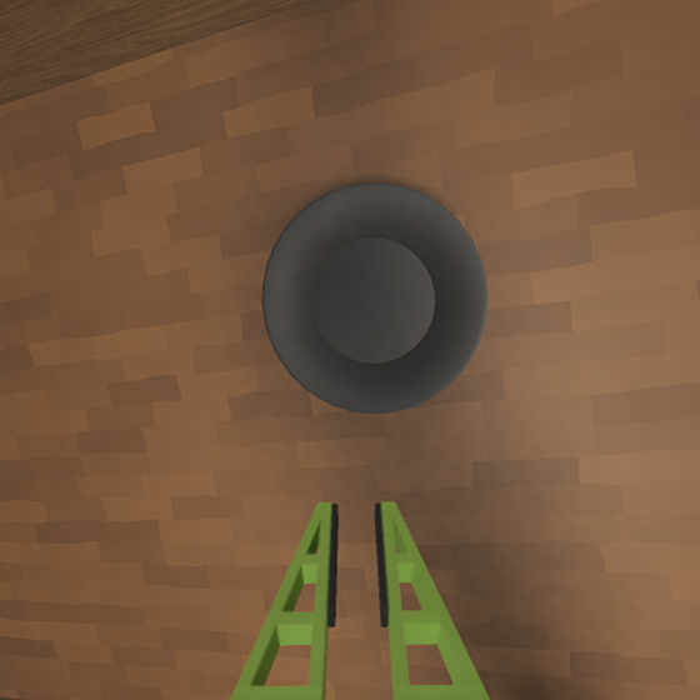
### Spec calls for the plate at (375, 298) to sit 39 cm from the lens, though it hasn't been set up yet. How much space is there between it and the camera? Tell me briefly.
In camera coordinates, the plate at (375, 298) has a depth of 33.3 cm.

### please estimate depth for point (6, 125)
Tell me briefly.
The camera is separated from point (6, 125) by 39.3 cm.

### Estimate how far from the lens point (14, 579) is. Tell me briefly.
Point (14, 579) is at a depth of 47.5 cm.

